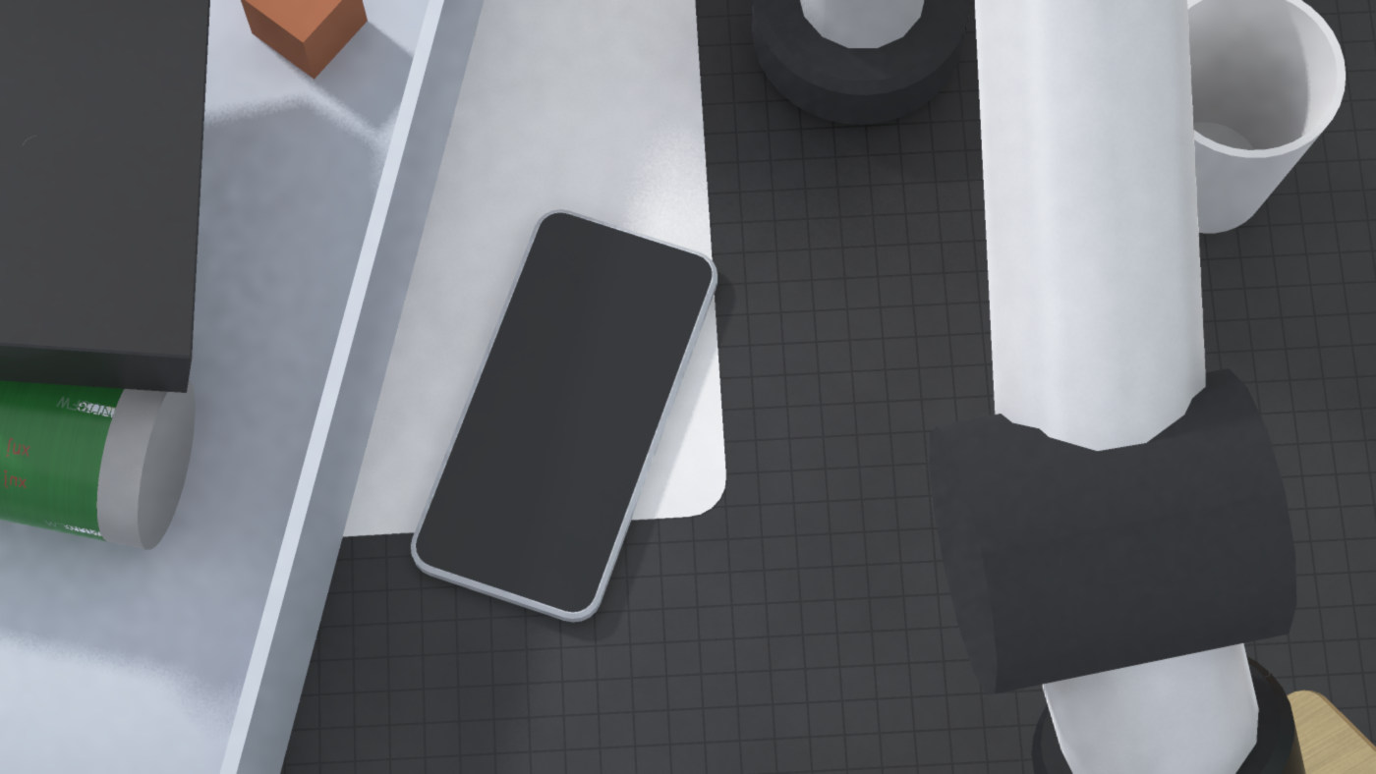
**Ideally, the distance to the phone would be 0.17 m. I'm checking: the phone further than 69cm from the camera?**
yes

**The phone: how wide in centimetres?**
7.4cm

